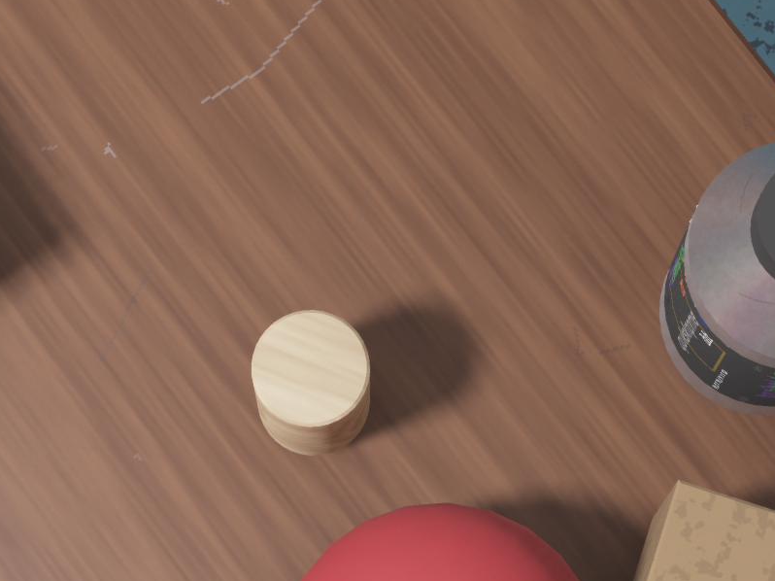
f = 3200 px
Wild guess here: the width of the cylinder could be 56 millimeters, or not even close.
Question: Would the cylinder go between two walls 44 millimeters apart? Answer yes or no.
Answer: yes

